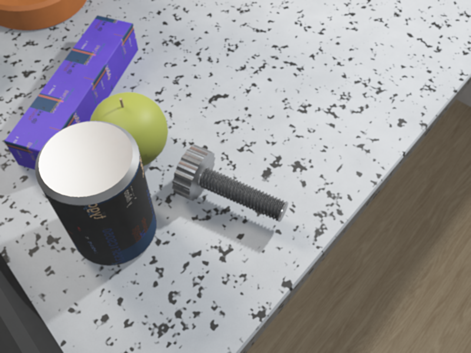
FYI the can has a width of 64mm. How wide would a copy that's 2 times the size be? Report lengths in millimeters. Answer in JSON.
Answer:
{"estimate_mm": 128}
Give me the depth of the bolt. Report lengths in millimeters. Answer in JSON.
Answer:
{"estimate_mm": 394}
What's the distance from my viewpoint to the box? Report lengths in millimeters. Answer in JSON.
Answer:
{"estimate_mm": 438}
